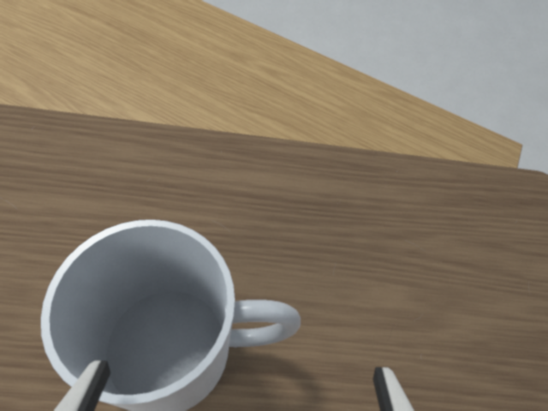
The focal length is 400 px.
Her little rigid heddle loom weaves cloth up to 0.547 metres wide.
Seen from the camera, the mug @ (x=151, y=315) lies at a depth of 0.256 metres.
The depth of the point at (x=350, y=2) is 1.861 metres.
